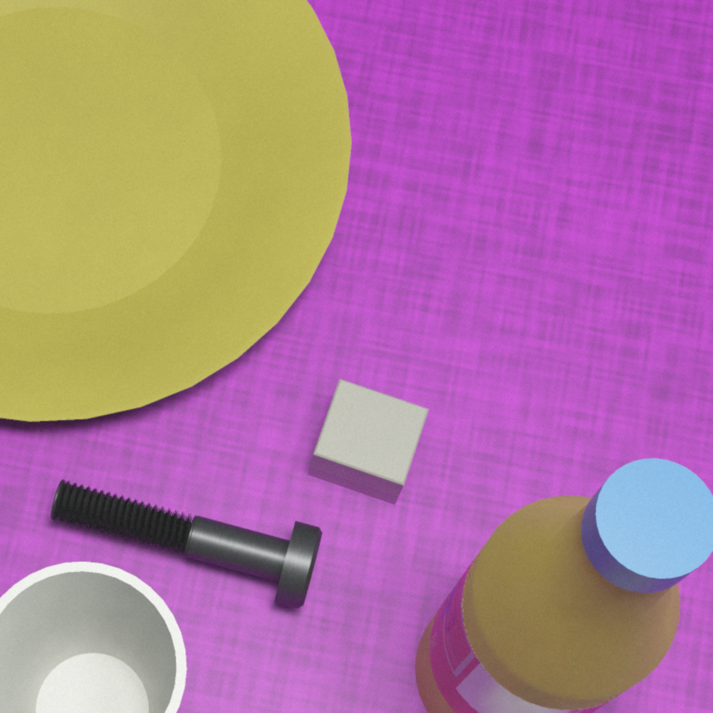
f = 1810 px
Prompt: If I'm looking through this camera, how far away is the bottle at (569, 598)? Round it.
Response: 48 cm

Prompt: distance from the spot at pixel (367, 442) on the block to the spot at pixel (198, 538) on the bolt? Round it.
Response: 7 cm

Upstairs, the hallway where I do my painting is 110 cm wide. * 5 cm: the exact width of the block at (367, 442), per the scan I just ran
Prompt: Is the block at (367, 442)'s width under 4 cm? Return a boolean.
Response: False

